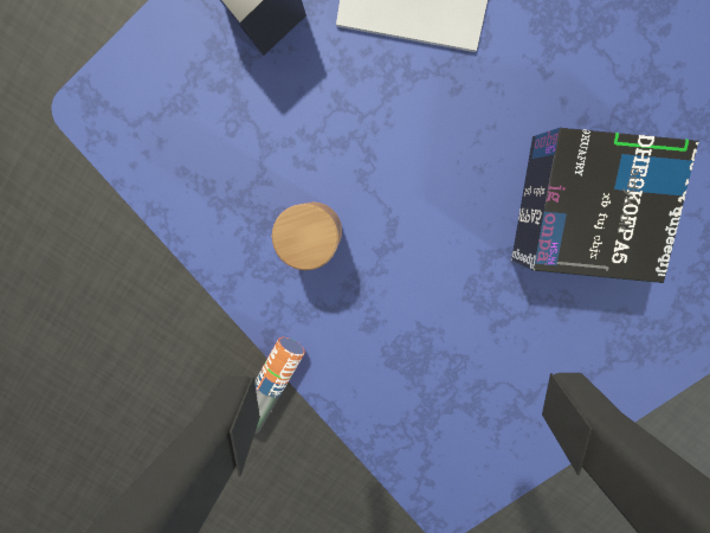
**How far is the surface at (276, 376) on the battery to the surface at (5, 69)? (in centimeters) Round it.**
27 cm

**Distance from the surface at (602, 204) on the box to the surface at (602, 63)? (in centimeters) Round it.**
9 cm

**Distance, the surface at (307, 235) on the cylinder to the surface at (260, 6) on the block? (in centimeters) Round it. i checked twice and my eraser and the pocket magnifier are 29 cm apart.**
12 cm

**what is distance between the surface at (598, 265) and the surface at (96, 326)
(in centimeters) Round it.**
34 cm

